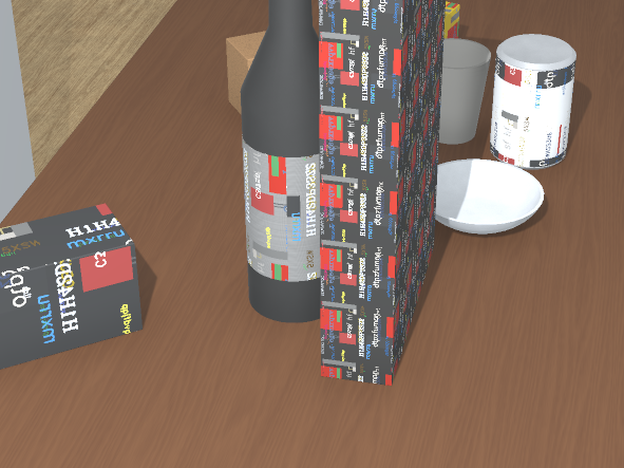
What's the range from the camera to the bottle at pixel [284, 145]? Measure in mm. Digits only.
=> 1012
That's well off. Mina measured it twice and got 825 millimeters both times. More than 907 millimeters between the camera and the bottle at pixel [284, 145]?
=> no
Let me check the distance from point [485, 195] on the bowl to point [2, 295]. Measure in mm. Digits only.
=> 371
